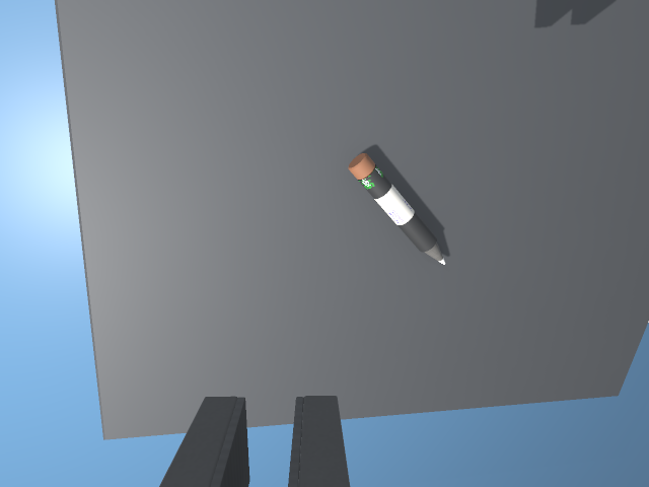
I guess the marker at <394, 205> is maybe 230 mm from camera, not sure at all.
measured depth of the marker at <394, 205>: 306 mm
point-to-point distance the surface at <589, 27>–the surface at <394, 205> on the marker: 189 mm
